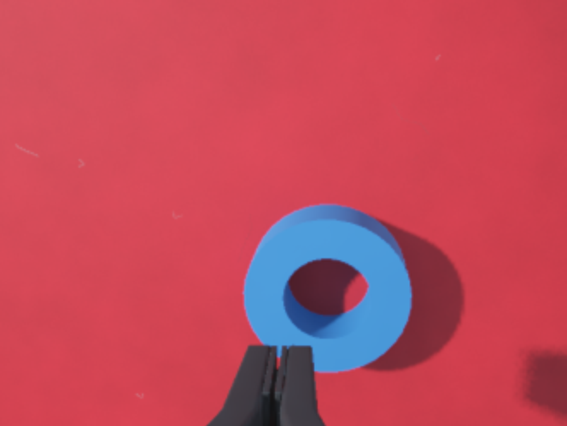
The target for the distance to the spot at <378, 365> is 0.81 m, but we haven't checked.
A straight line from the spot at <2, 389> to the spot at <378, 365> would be 0.16 m long.
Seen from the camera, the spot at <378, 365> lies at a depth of 0.23 m.
